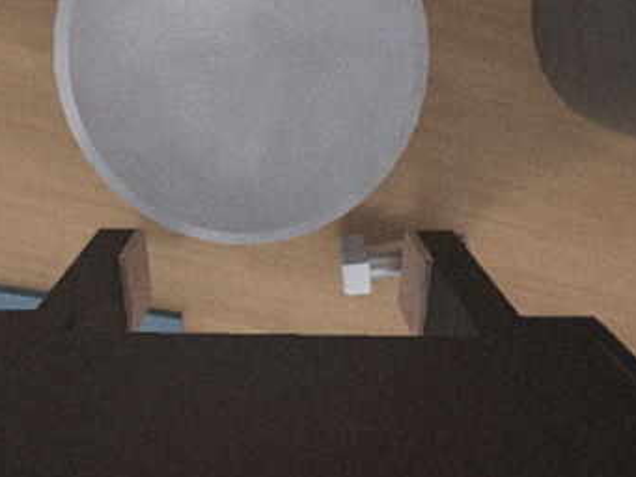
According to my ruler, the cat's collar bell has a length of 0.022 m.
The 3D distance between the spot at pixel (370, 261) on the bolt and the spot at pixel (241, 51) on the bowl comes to 0.062 m.
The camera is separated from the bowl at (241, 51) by 0.112 m.
